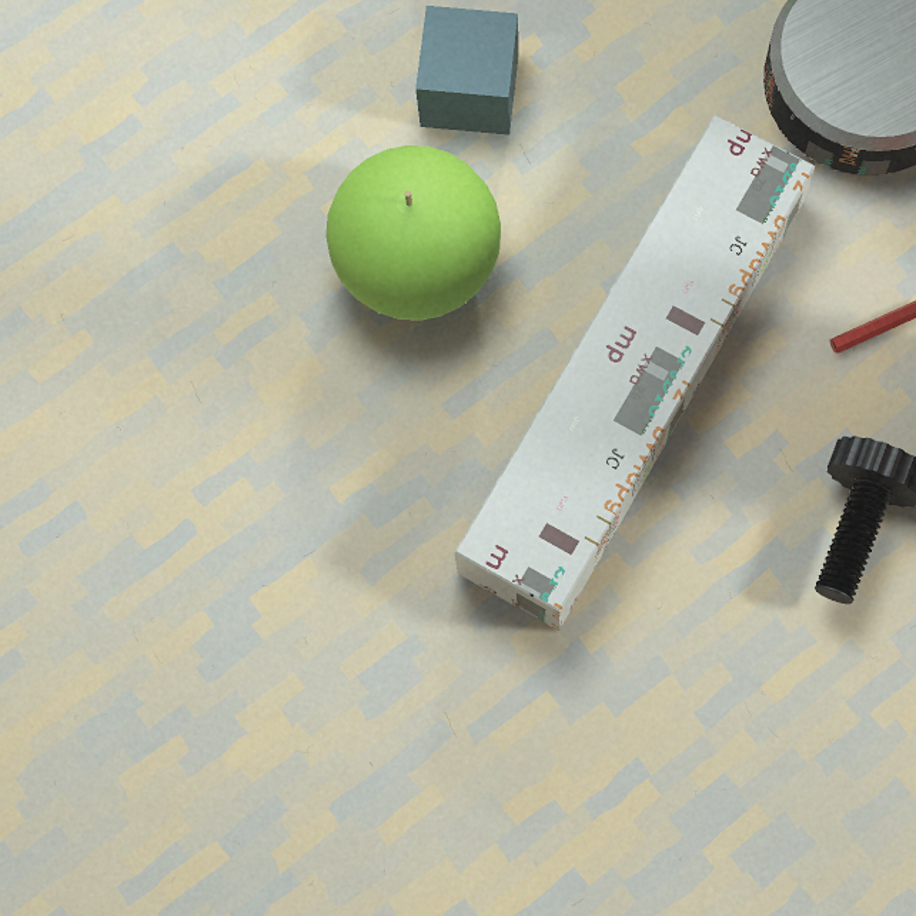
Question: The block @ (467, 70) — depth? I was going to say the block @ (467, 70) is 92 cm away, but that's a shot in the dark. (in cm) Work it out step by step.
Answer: Physical span ≈ 3.9 cm
Edges: (419, 65), (515, 74)
Apparent span = sqrt((515 - 419)^2 + (74 - 65)^2) = 96 px
Focal length ≈ 2150 px
Distance = focal length * physical span / apparent span = 2150 * 3.9 / 96 = 87.3 cm
